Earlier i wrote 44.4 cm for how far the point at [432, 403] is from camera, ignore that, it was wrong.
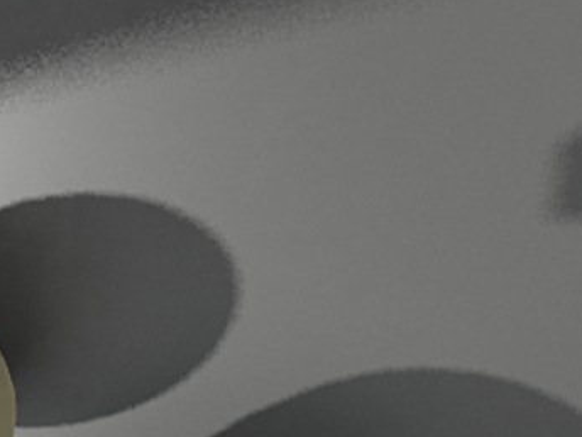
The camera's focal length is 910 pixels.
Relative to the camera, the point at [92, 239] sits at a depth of 20.9 cm.
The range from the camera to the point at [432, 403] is 22 cm.
